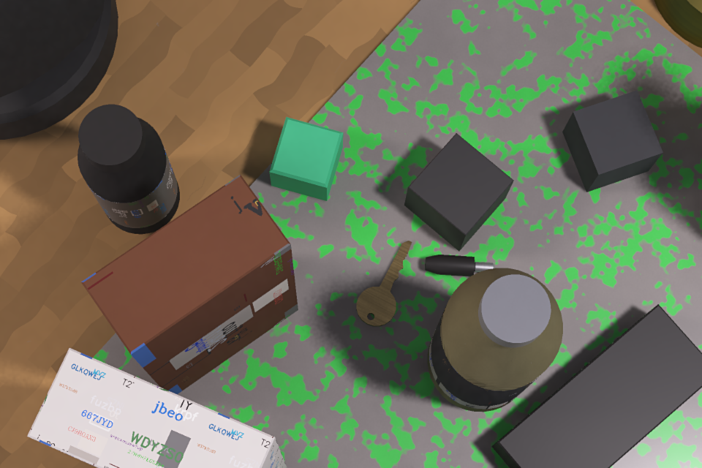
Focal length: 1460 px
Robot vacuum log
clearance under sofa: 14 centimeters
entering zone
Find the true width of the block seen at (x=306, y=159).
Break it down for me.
Distance ≈ 77.0 cm
Opposite edges: (276, 150), (336, 167)
Size in the image = √((336 − 276)² + (167 − 150)²) = 62 px
Real size = distance × size in the image ÷ focal length = 77.0 × 62 ÷ 1460 = 3.3 cm
